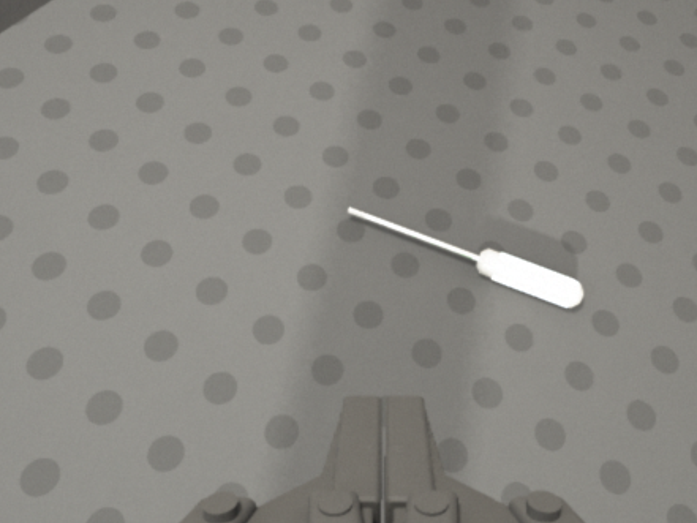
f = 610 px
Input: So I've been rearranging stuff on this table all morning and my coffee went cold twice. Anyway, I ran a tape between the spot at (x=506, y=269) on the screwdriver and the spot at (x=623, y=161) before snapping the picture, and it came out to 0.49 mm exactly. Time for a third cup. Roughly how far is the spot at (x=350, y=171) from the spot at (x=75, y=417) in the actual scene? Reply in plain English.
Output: Around 189 mm.
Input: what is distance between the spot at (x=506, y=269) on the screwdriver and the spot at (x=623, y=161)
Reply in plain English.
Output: Roughly 128 mm. The 0.49 mm figure must have the wrong number or unit.
